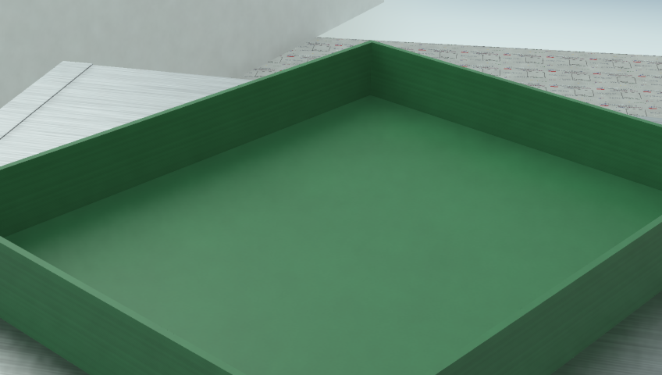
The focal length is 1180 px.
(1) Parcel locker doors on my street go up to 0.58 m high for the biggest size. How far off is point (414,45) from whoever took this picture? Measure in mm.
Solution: 5063
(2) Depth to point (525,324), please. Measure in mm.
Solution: 315
